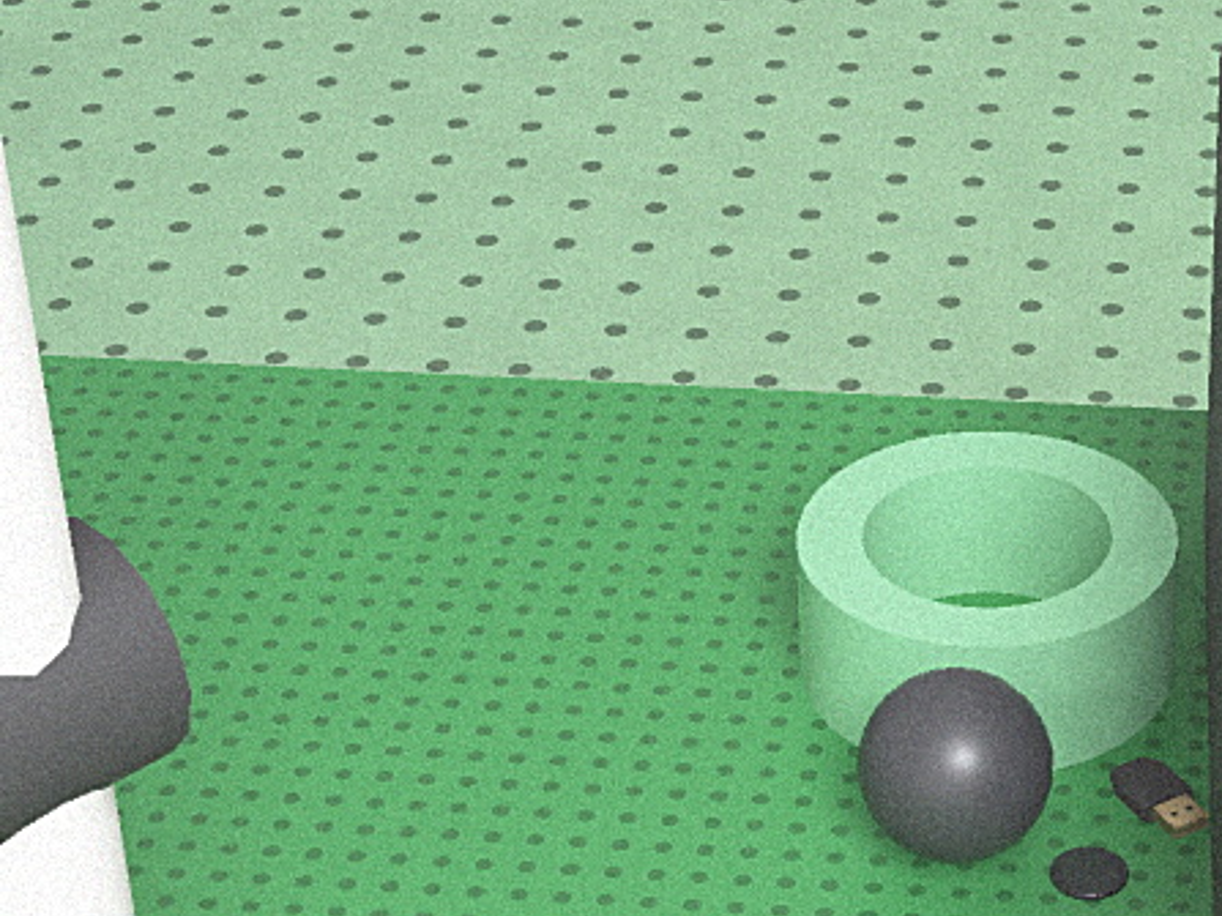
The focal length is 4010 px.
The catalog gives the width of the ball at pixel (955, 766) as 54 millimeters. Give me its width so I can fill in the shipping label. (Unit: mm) 54 millimeters
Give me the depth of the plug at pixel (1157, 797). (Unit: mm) 1167 millimeters
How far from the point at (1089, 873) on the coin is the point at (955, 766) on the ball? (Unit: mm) 58 millimeters
